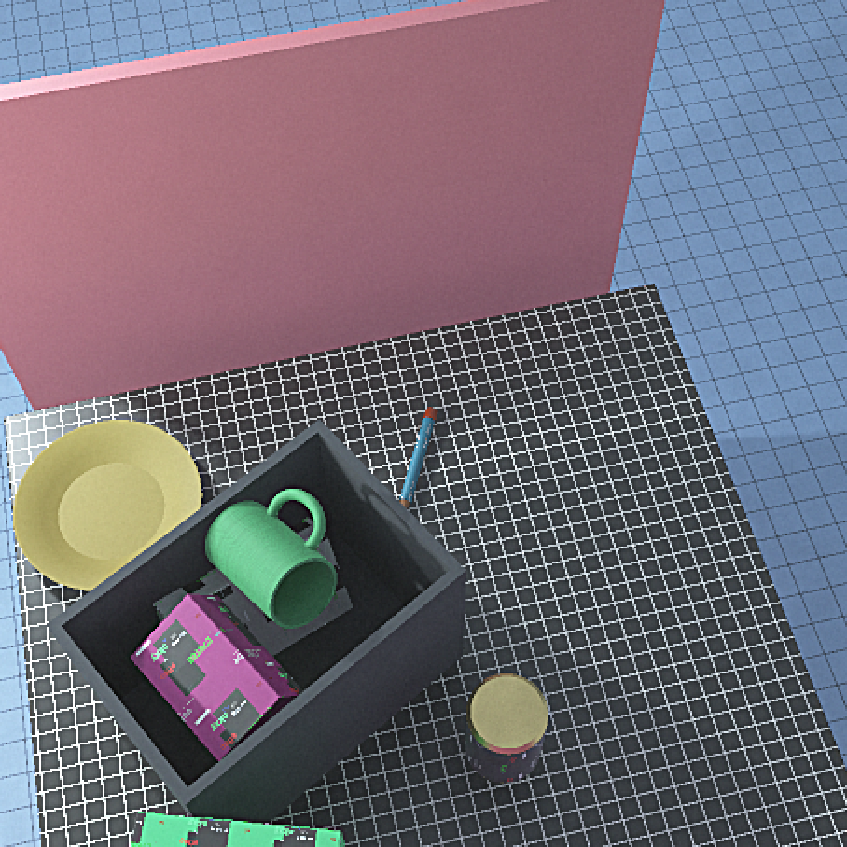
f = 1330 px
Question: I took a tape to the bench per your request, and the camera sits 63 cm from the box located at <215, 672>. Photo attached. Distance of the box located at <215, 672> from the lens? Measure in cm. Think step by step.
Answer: Distance from the camera = 63.0 cm, as given
There's nothing to calculate: the depth is 63.0 cm.
